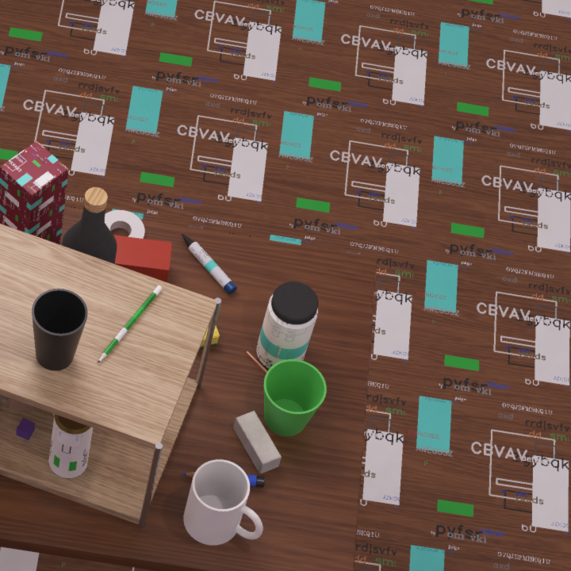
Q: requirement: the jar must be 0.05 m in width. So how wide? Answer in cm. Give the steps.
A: Depth ≈ 280.9 cm
Edge pixels: (264, 319), (311, 333)
Span in the image = √((311 - 264)² + (333 - 319)²) = 49 px
Focal length ≈ 2000 px
Actual span = depth × span in the image / focal length = 280.9 × 49 / 2000 = 6.9 cm
